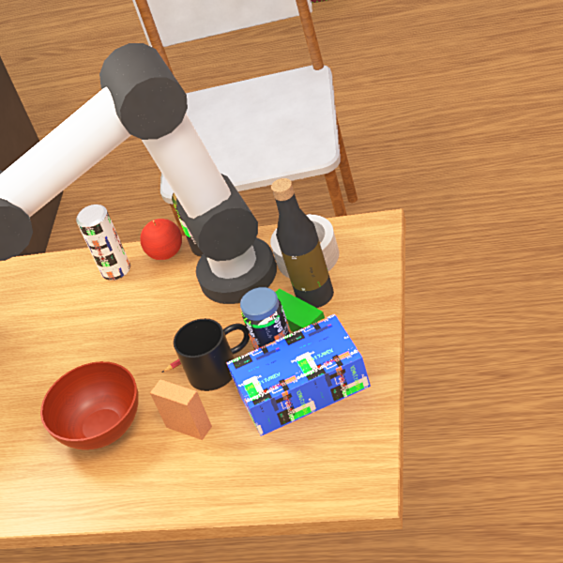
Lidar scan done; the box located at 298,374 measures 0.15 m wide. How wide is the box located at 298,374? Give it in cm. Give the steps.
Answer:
Physical size ≈ 15.0 cm (as stated)
There's nothing to calculate: the width is 15.0 cm.
